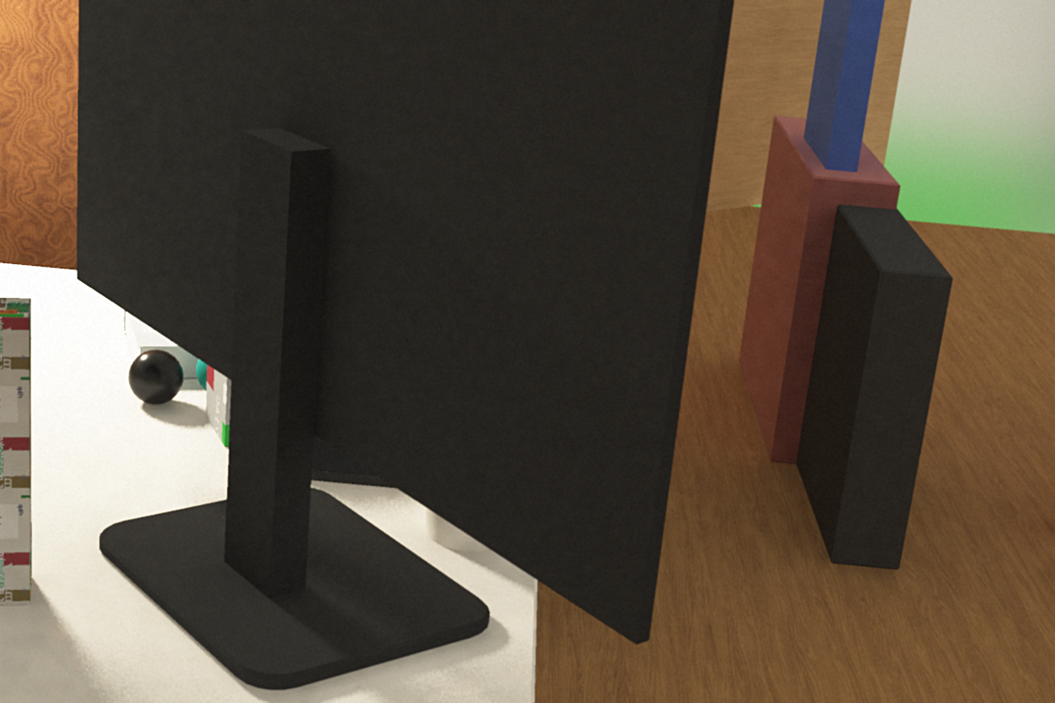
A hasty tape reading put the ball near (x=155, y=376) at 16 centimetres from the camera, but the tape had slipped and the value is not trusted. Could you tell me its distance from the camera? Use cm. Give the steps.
Physical span ~ 4.2 cm
Opposite edges: (128, 377), (183, 377)
Apparent span = 183 - 128 = 55 px
Focal length ~ 1680 px
Depth = focal length * physical span / apparent span = 1680 * 4.2 / 55 = 128.3 cm
